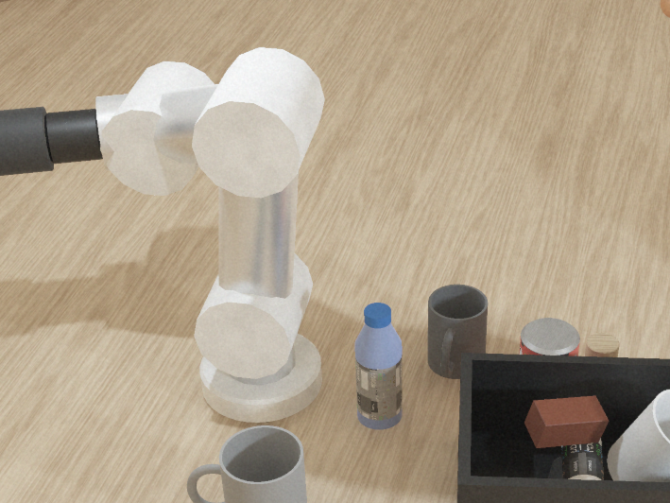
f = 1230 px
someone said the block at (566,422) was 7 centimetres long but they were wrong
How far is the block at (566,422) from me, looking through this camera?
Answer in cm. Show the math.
Actual size: about 8.5 cm
Opposite edges: (526, 425), (607, 418)
Size in pixels = sqrt((607 - 526)^2 + (425 - 418)^2) = 81 px
Depth = focal length * actual size / size in pixels = 1230 * 8.5 / 81 = 129.1 cm
